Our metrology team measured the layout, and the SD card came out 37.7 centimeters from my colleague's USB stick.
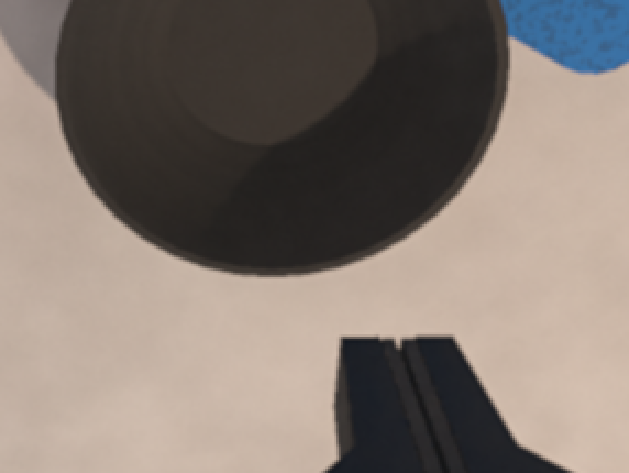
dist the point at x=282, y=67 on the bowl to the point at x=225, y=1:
2.6 centimeters.
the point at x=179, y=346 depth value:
29.1 centimeters.
